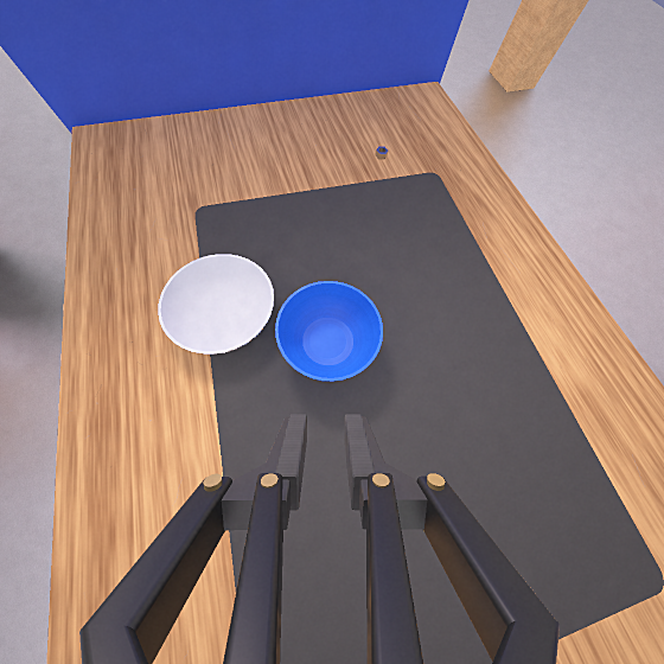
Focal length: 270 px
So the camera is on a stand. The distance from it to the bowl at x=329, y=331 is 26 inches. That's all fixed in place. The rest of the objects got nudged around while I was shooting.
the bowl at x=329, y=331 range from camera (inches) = 26
